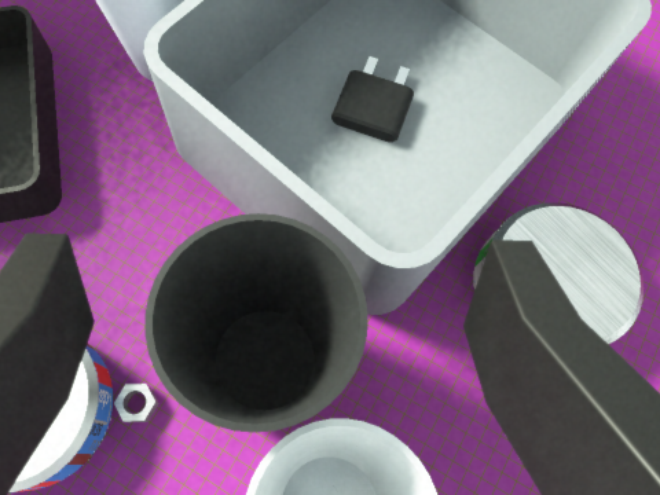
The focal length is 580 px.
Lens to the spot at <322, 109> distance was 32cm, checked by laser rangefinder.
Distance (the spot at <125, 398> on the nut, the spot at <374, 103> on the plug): 19.2cm
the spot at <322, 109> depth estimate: 32cm
